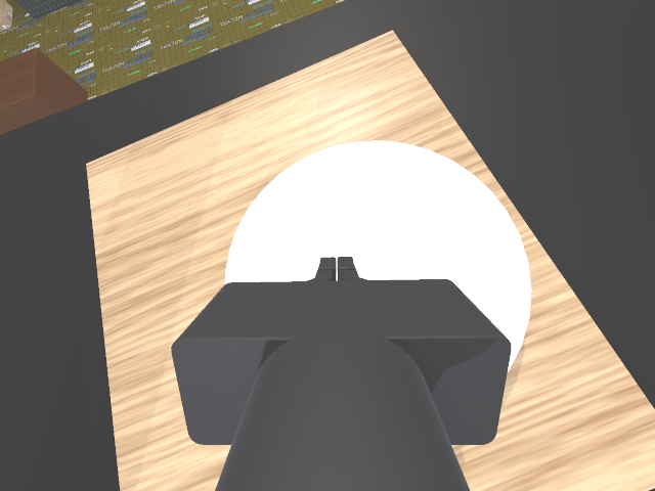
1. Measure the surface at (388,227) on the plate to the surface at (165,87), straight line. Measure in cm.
About 26.8 cm.
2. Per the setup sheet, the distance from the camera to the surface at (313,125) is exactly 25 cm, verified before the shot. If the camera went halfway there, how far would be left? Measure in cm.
12.5 cm.
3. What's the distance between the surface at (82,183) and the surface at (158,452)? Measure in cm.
About 24 cm.
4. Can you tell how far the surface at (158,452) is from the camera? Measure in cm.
About 19 cm.
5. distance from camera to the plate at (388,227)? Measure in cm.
About 20.8 cm.
